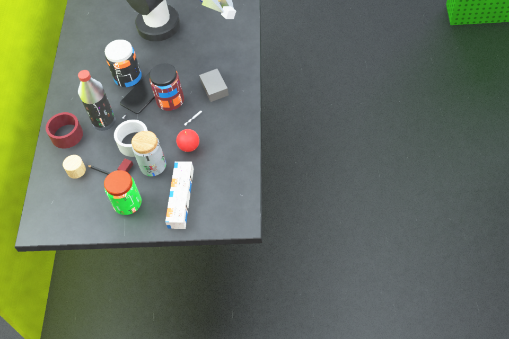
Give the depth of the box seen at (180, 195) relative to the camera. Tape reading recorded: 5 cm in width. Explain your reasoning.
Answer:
True size: about 5.0 cm, as given
Edge pixels: (169, 194), (189, 196)
Apparent size = sqrt((189 - 169)^2 + (196 - 194)^2) = 20 px
Focal length: about 690 px
Depth = focal length * true size / apparent size = 690 * 5.0 / 20 = 172.5 cm
